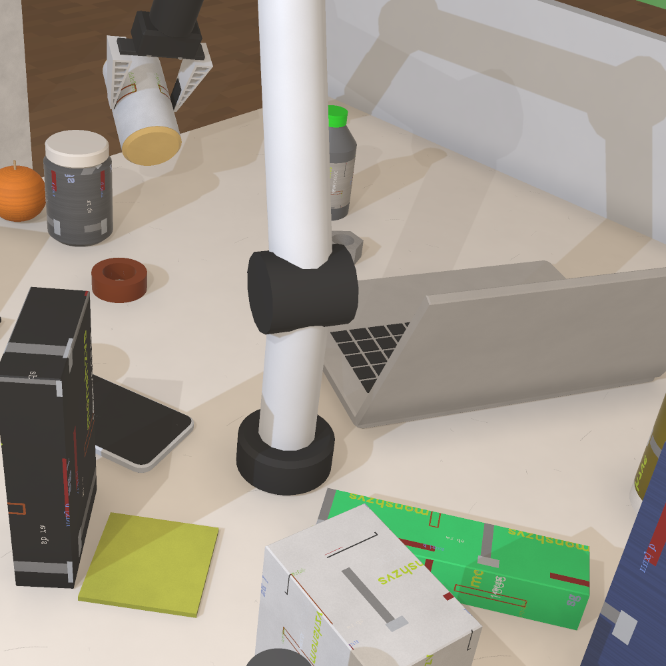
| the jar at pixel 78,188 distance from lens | 100.7 cm |
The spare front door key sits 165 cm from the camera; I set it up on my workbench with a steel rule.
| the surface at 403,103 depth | 137.4 cm |
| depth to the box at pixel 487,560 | 69.9 cm |
